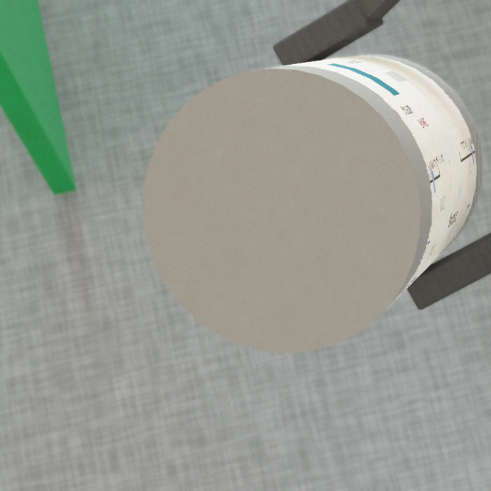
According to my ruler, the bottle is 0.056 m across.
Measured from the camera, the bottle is 0.288 m away.
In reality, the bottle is 0.056 m wide.
